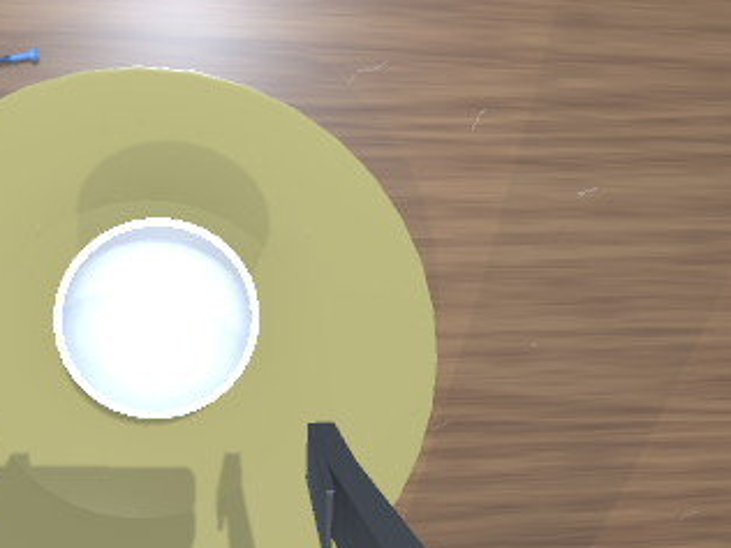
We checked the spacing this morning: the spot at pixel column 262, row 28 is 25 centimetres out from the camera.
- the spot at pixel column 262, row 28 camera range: 25 centimetres
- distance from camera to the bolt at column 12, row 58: 21 centimetres
